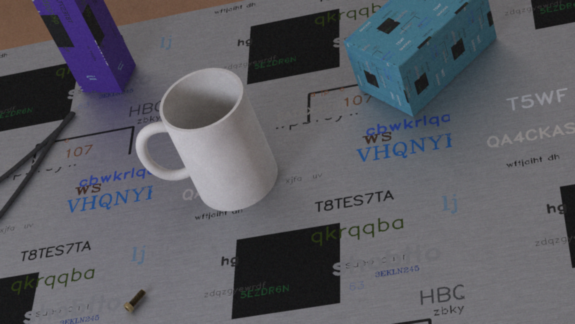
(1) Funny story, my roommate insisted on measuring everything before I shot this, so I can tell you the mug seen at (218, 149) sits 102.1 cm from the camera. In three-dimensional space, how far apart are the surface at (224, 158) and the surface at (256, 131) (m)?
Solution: 0.036 m.
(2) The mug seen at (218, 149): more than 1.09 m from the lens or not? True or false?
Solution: False.
